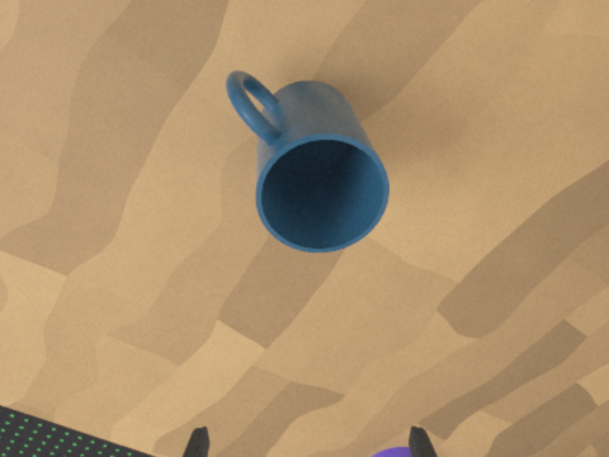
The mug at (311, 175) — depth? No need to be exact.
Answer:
13 inches
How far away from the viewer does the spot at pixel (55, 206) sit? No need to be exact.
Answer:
14 inches
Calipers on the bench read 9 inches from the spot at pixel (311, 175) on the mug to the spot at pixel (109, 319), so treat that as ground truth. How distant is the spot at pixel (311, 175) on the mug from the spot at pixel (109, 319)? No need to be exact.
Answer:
9 inches
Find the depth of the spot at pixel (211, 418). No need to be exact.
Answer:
19 inches
